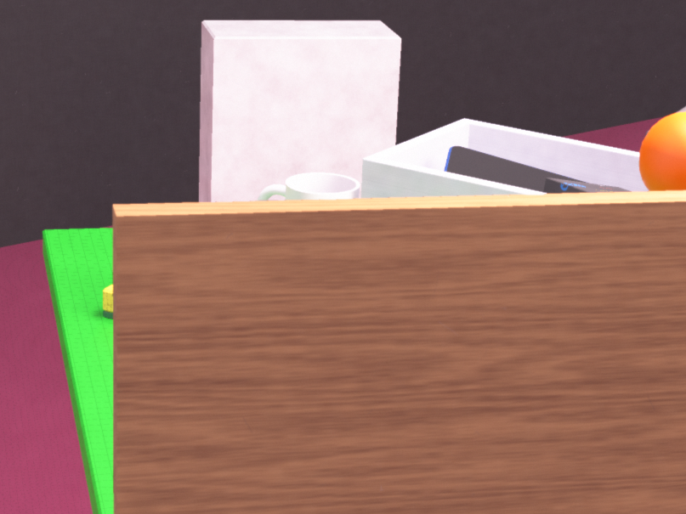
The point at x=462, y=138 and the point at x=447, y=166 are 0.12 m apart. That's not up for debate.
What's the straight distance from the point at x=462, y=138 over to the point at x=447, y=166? 0.12 m.
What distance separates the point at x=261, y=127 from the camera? 3.18 m.
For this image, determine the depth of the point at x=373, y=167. 1.52 m.
